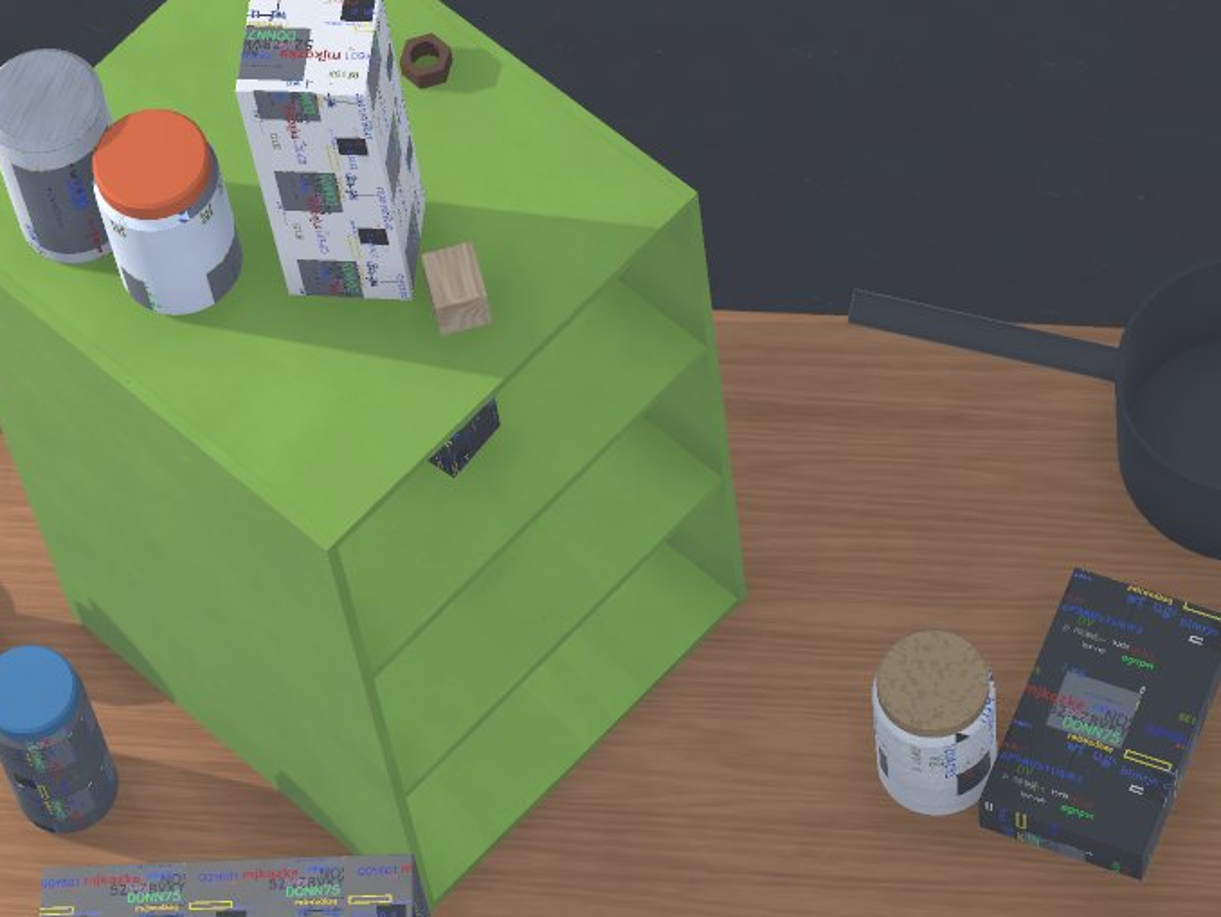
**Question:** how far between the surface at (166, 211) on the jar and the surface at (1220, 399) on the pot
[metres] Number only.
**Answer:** 0.84

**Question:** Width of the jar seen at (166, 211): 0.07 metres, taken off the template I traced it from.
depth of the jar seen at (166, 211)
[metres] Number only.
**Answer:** 2.78

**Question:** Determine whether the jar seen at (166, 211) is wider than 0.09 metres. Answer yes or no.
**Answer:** No

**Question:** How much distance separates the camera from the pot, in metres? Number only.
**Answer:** 3.33

